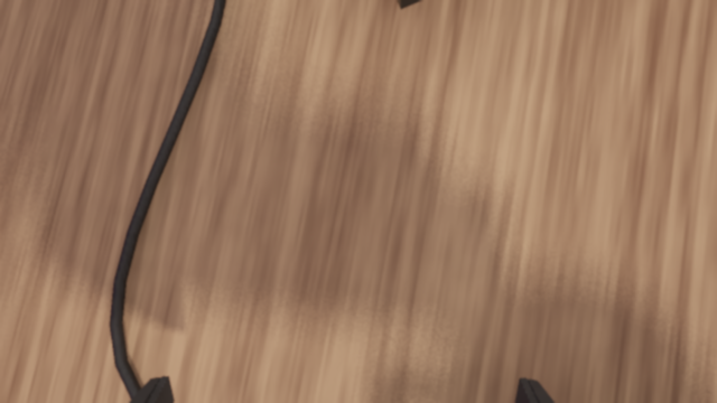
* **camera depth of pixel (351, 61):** 0.147 meters
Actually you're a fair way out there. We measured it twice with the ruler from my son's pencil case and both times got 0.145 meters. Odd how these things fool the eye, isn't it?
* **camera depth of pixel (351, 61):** 0.145 meters
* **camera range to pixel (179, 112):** 0.145 meters
